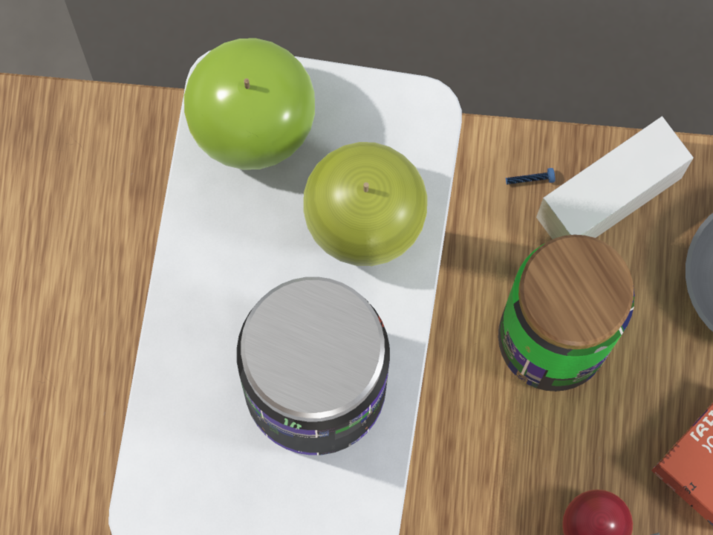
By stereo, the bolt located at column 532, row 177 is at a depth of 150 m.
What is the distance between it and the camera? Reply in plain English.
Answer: About 146.4 cm, going by the photo. Is 150 m a typo?
